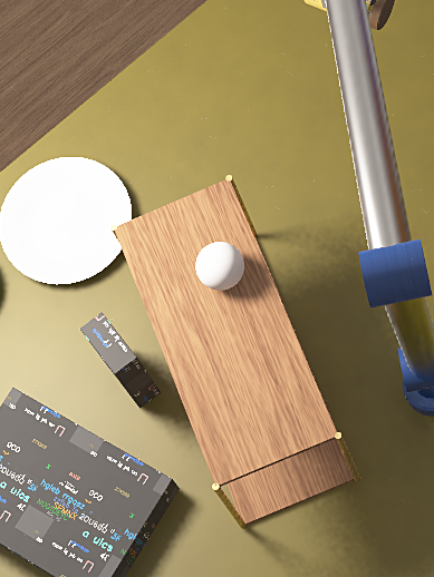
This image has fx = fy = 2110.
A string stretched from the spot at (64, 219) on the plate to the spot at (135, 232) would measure 1 ft.
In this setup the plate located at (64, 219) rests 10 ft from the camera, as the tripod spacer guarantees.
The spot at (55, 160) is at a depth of 10 ft.
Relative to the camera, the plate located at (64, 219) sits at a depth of 10 ft.
